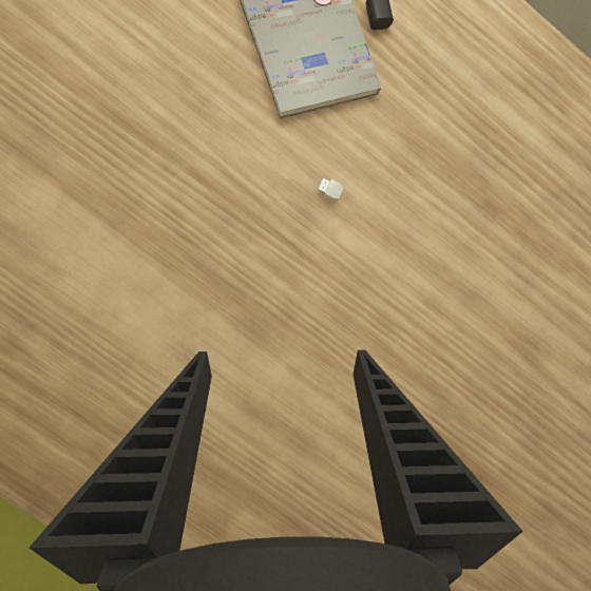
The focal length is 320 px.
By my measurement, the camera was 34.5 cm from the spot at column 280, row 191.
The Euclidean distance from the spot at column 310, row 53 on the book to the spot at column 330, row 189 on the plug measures 15.1 cm.
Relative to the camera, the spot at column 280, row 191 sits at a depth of 34.5 cm.
